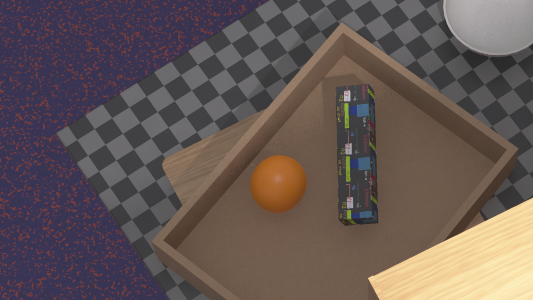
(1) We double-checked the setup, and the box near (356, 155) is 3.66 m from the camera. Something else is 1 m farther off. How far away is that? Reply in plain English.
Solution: It works out to 4.66 m.
